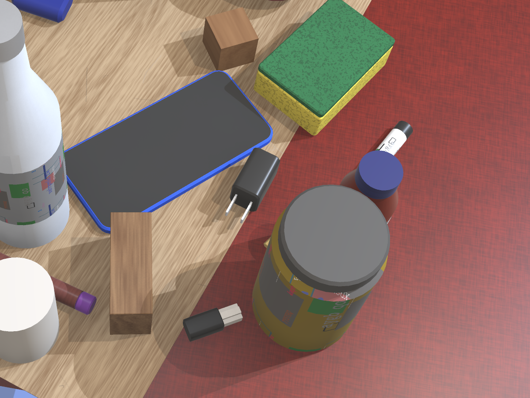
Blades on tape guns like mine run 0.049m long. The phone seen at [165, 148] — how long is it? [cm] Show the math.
Depth: about 74.9 cm
Opposite edges: (77, 198), (252, 103)
Size in pixels = sqrt((252 - 77)^2 + (198 - 103)^2) = 199 px
Focal length: about 970 px
True size = depth * size in pixels / focal length = 74.9 * 199 / 970 = 15.4 cm
